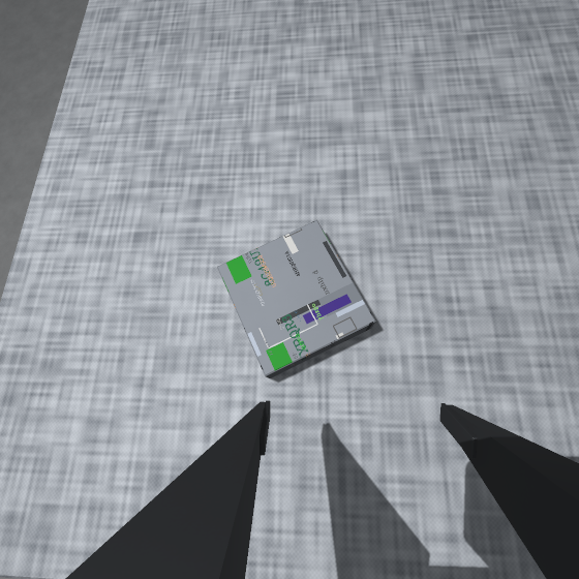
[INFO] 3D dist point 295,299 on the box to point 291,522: 13.7 cm
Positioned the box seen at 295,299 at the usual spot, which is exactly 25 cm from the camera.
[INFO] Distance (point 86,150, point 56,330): 18.2 cm
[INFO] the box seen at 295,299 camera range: 25 cm
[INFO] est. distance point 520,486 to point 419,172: 26.1 cm
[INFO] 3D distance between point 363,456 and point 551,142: 31.2 cm
